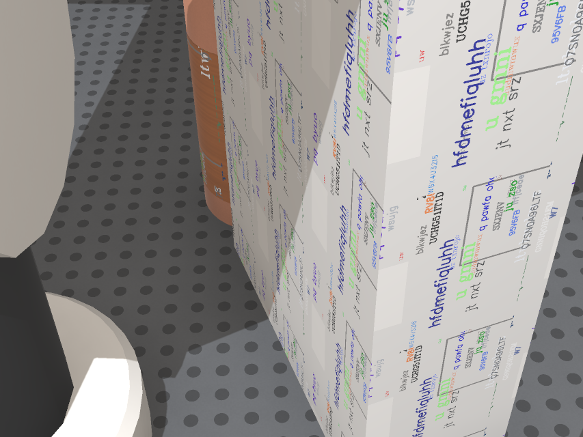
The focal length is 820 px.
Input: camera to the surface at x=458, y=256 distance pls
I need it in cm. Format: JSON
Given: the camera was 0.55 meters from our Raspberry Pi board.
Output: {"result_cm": 22.2}
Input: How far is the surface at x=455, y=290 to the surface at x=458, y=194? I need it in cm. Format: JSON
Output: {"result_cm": 3.7}
